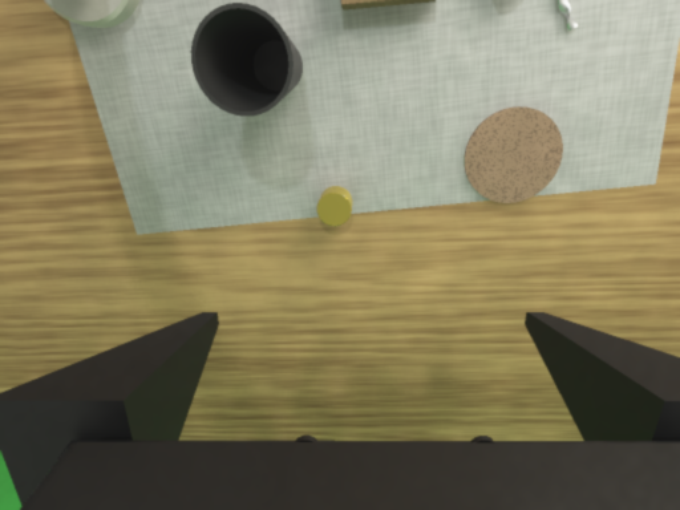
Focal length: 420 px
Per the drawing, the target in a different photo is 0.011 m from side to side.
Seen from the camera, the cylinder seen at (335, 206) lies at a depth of 0.4 m.
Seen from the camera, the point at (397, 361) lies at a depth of 0.5 m.
